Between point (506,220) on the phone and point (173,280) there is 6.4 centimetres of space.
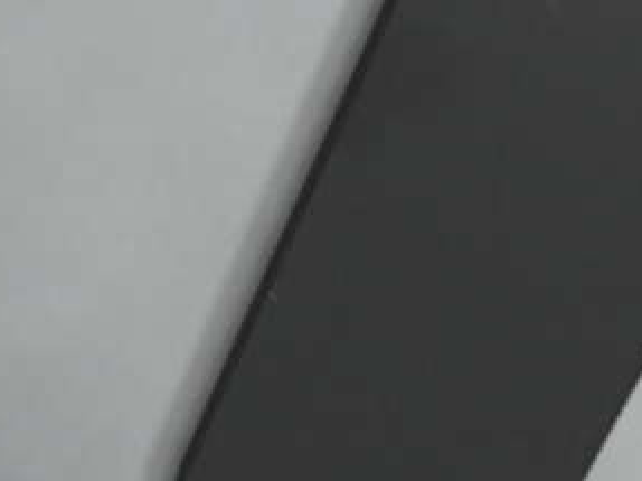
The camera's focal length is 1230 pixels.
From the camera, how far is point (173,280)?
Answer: 23.5 centimetres
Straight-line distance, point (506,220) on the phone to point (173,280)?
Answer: 6.4 centimetres
